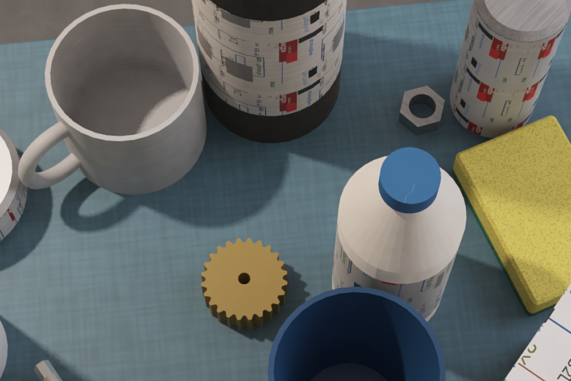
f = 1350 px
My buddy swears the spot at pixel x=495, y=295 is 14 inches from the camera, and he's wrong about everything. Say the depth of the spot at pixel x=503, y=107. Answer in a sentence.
Seen from the camera, the spot at pixel x=503, y=107 lies at a depth of 31.6 inches.

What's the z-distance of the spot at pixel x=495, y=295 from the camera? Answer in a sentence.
The z-distance from the camera to the spot at pixel x=495, y=295 is 31.9 inches.

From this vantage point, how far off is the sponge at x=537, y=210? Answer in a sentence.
The sponge at x=537, y=210 is at a depth of 31.6 inches.

